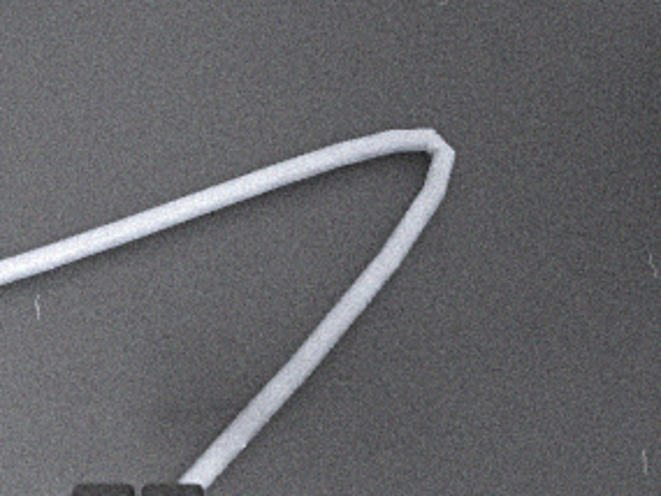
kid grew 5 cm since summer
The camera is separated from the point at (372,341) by 17 cm.
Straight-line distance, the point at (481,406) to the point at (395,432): 2 cm.
